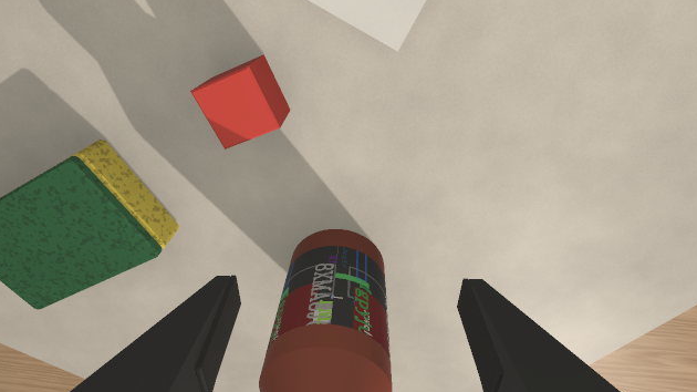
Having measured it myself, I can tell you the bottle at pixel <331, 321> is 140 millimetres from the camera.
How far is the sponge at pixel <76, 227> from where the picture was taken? 167 millimetres
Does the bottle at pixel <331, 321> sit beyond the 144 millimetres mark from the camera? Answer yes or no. no
